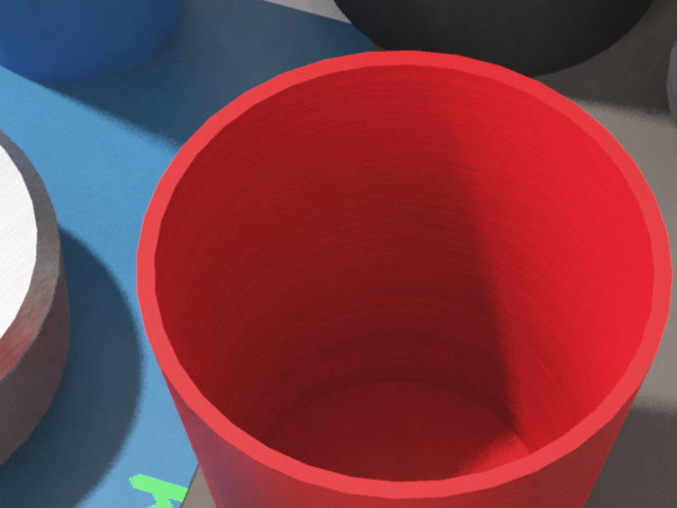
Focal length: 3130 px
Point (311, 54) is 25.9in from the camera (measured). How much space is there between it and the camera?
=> 25.9in.
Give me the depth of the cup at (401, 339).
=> 23.6in.
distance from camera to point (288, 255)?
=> 22.6in.
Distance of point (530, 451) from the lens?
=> 23.6in.
